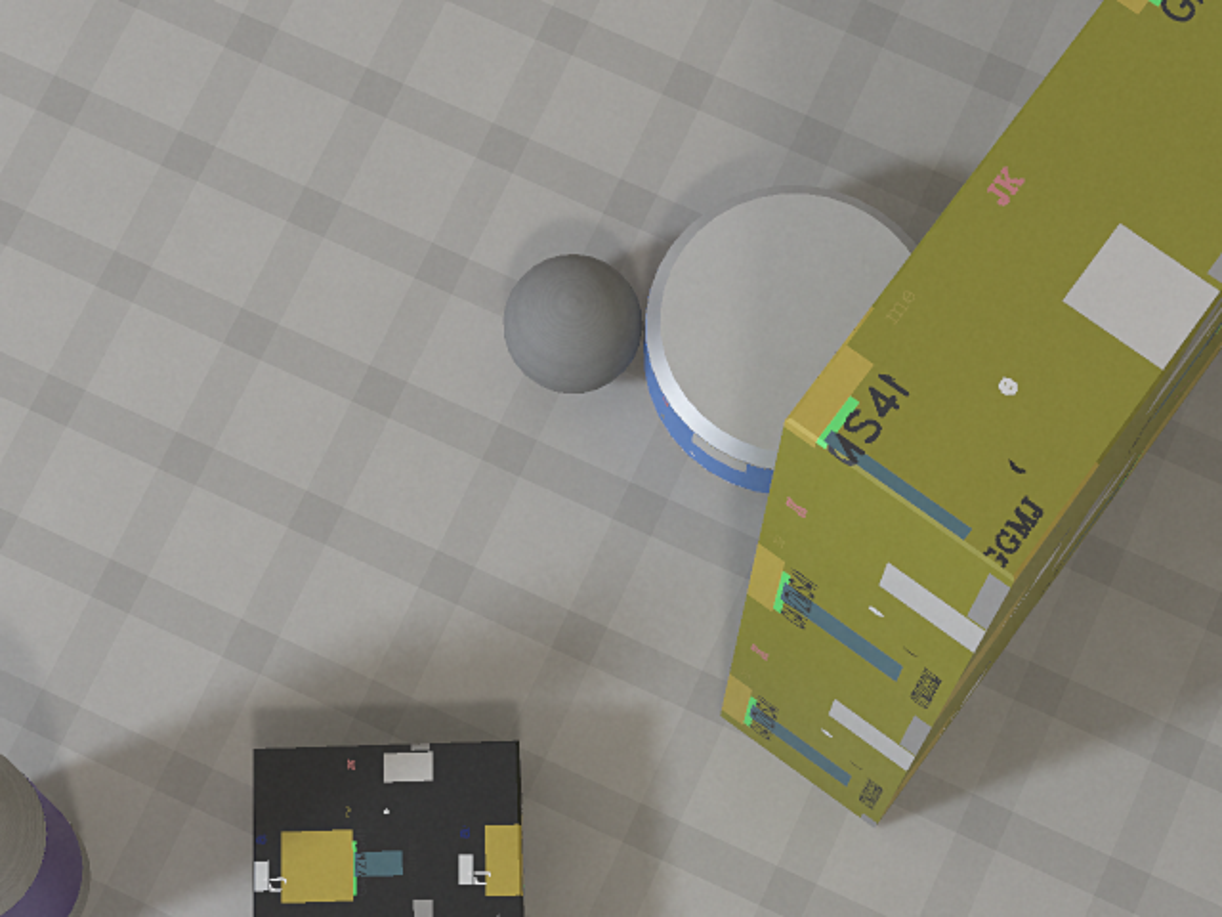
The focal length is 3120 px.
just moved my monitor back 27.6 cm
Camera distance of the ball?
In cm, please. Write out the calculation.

Actual size ≈ 3.8 cm
Endpoints: (505, 323), (640, 323)
Apparent size = 640 - 505 = 135 px
Depth = focal length * actual size / apparent size = 3120 * 3.8 / 135 = 87.8 cm
